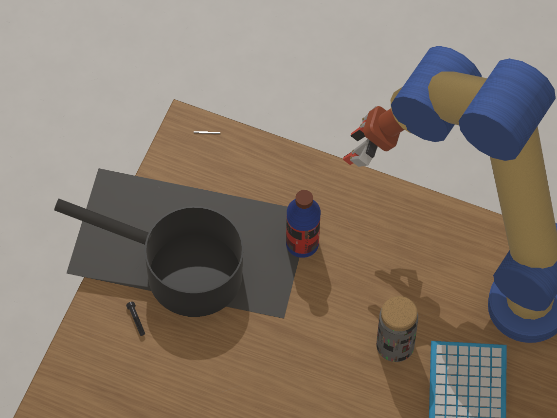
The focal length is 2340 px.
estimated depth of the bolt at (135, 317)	4.04 metres
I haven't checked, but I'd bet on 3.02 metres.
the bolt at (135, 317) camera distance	4.04 metres
